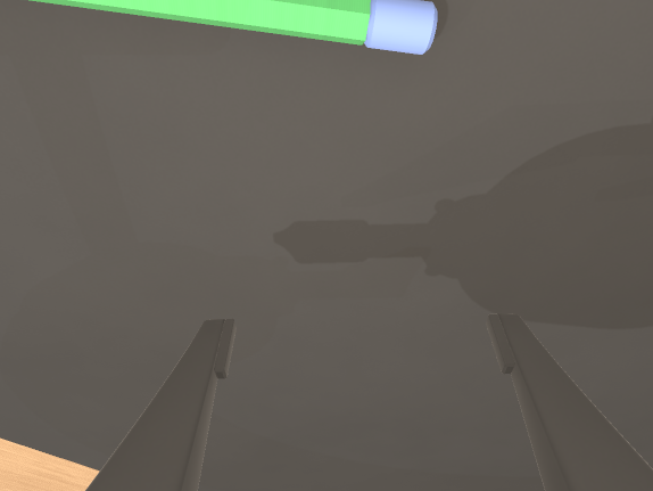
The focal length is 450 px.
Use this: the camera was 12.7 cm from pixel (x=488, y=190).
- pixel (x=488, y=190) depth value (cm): 12.7
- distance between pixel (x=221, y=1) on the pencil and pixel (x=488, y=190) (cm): 8.5
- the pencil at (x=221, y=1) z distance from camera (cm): 8.4
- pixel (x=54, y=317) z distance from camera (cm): 16.8
